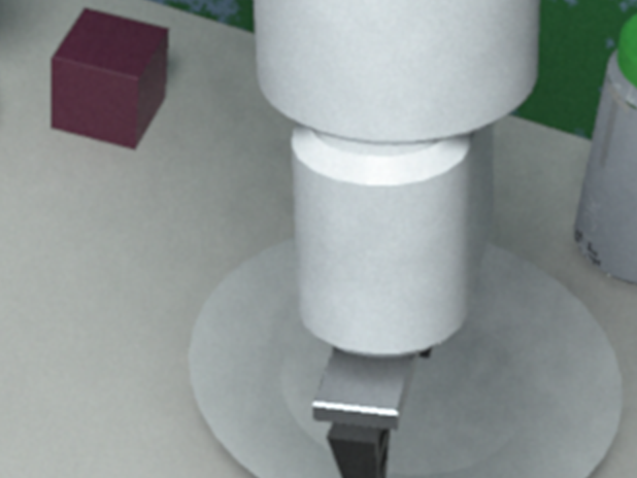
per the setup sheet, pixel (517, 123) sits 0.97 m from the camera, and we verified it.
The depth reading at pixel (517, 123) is 0.97 m.
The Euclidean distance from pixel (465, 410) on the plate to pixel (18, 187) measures 0.21 m.
